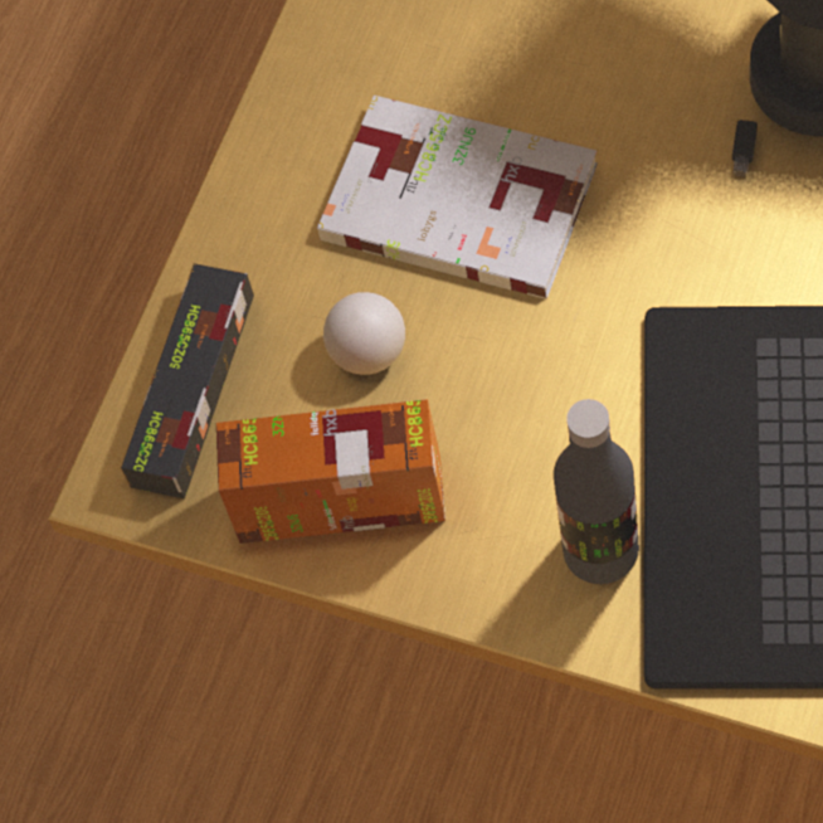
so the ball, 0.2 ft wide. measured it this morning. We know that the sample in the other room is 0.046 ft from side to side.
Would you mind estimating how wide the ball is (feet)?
0.2 ft

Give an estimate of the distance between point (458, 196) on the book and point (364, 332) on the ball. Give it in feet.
About 0.5 ft

